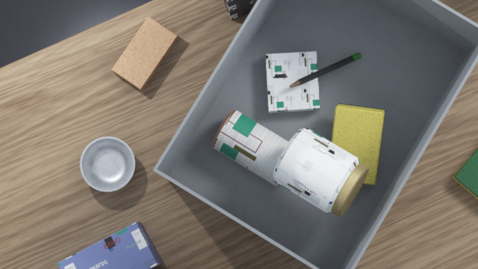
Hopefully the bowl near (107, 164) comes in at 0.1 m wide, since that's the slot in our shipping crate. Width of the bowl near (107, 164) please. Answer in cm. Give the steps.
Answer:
Distance ≈ 203.9 cm
Endpoints: (80, 164), (134, 164)
Span in pixels = 134 − 80 = 54 px
Focal length ≈ 1360 px
Real span = distance × span in pixels ÷ focal length = 203.9 × 54 ÷ 1360 = 8.1 cm
